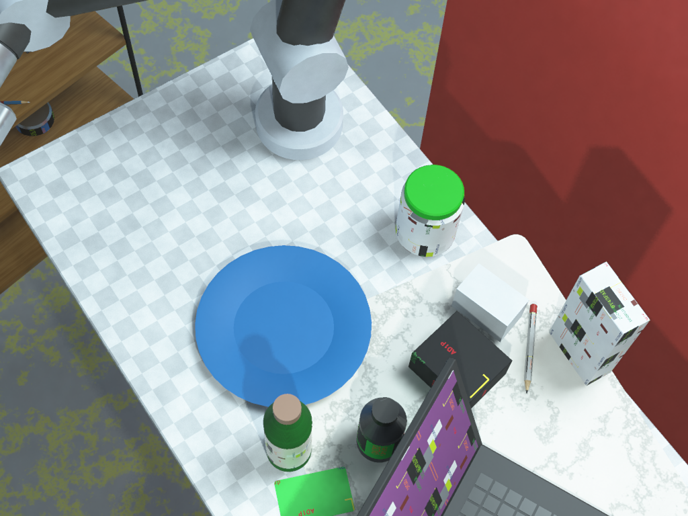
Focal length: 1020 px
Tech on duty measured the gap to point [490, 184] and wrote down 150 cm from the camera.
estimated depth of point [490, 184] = 150 cm
